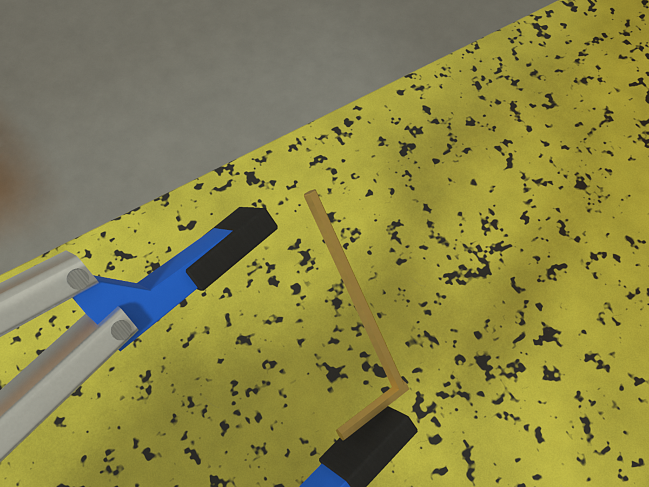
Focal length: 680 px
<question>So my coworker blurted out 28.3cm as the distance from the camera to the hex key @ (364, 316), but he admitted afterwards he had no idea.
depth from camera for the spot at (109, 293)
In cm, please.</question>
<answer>15.5cm</answer>
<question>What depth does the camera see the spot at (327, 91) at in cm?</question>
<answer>156.7cm</answer>
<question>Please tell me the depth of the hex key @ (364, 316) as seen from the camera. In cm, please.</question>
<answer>19.5cm</answer>
